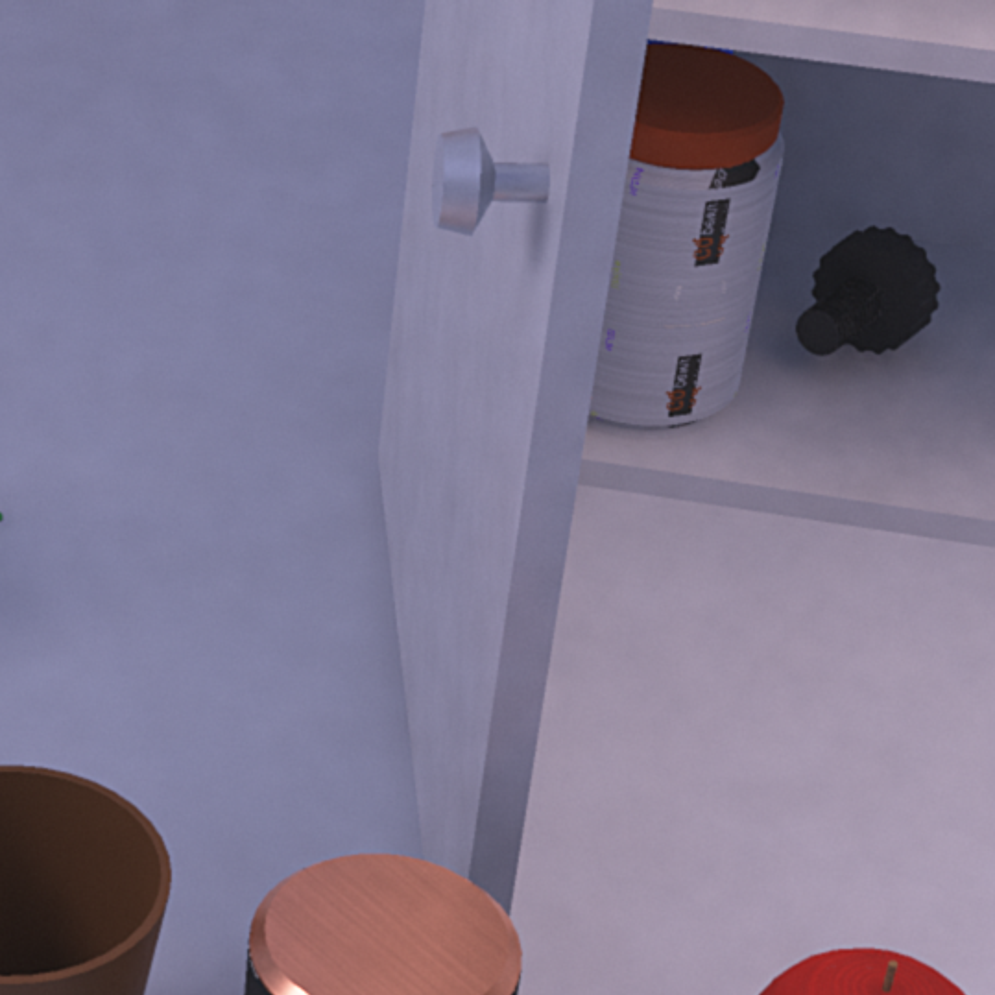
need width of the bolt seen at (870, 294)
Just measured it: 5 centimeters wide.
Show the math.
Real size ≈ 5.0 cm (as stated)
So the width is 5.0 cm.
